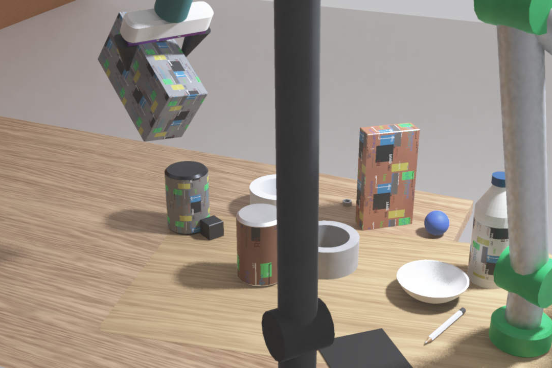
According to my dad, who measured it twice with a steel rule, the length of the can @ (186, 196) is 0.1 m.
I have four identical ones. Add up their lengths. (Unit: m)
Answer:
0.4 m
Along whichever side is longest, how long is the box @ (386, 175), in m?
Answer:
~0.15 m
